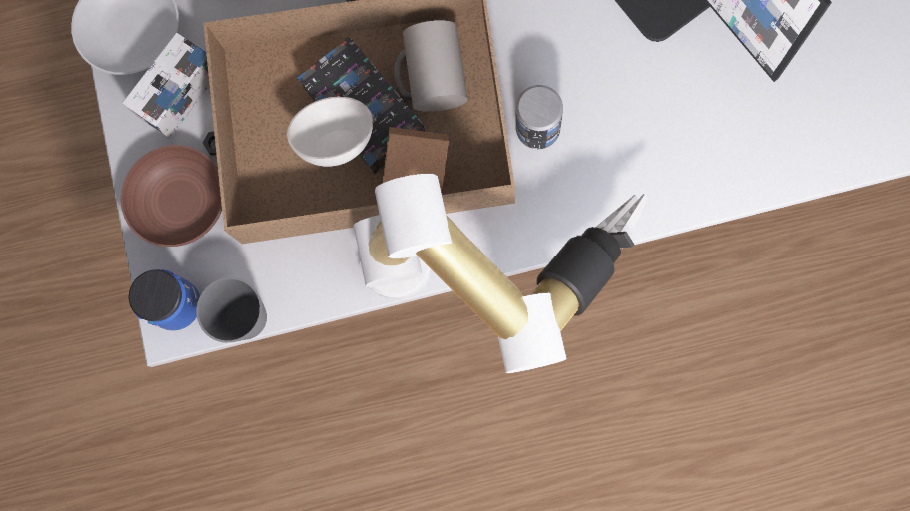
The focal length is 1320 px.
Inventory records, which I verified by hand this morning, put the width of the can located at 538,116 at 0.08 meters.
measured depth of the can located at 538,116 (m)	2.36
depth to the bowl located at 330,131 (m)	2.43
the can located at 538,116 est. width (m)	0.08
